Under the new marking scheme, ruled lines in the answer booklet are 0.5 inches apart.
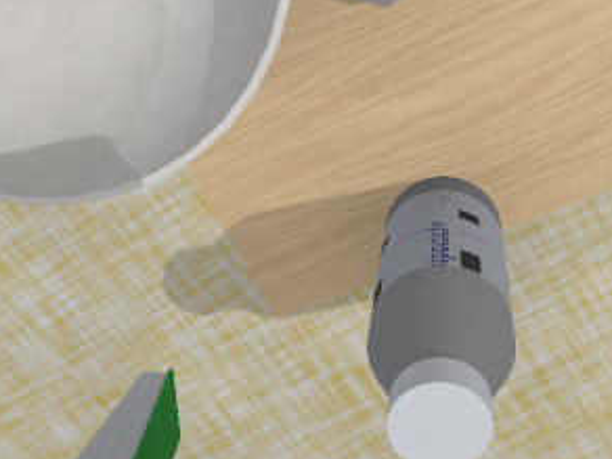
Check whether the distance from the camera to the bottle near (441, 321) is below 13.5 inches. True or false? true
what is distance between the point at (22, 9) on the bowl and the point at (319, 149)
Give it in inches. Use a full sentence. The segment joining the point at (22, 9) on the bowl and the point at (319, 149) has a length of 4.8 inches.
